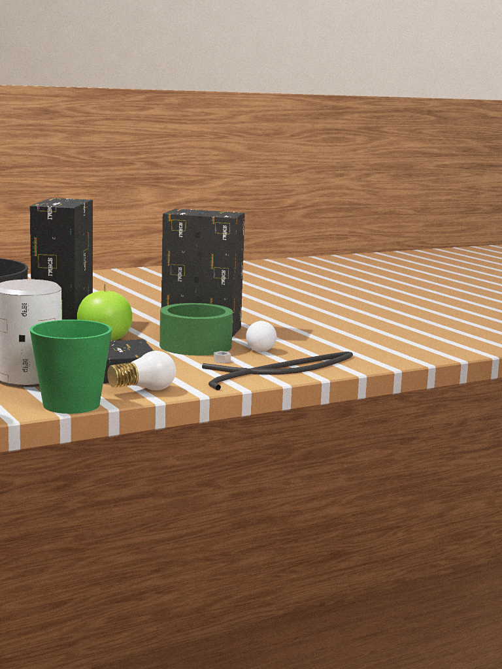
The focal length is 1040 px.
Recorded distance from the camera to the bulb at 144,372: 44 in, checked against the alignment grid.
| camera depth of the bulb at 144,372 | 44 in. |
